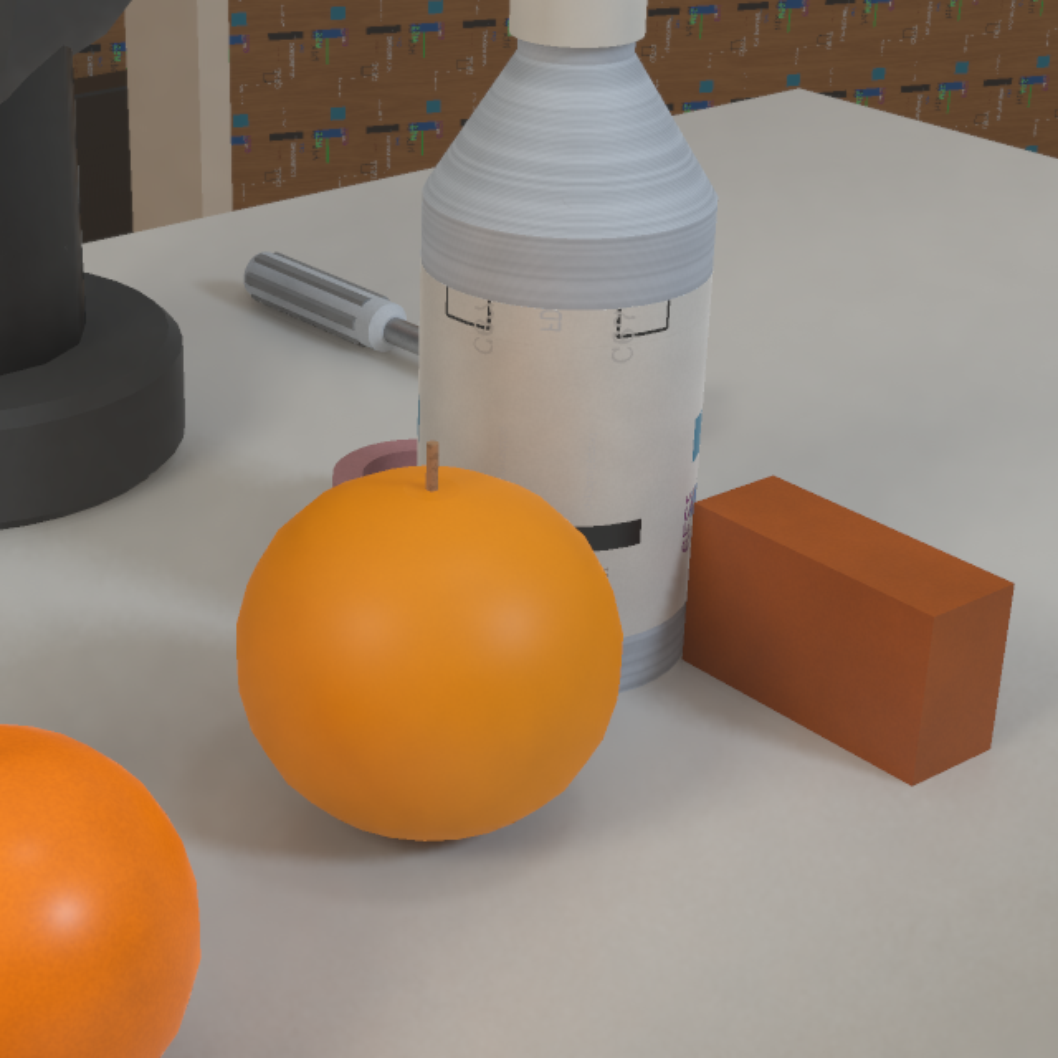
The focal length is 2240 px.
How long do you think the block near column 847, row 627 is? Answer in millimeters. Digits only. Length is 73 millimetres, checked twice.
73
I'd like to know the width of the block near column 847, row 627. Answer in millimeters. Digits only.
46
